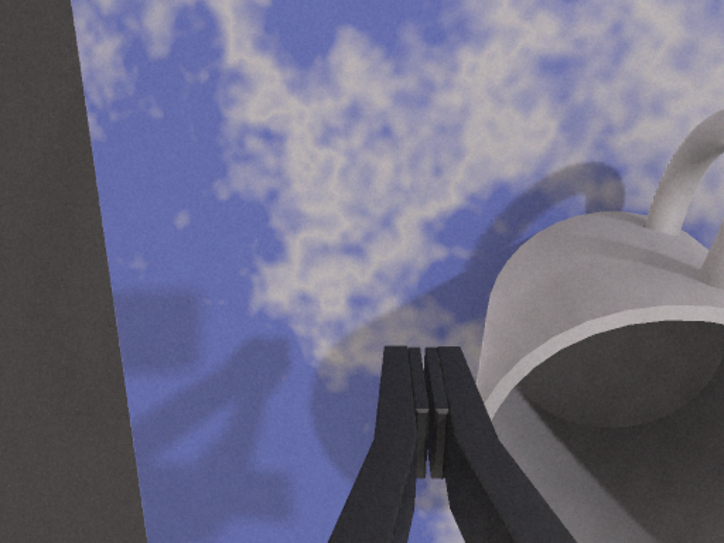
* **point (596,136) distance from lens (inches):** 7.8
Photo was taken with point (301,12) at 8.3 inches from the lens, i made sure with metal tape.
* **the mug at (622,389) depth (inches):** 8.5
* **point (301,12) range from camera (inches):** 8.3
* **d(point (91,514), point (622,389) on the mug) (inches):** 67.9
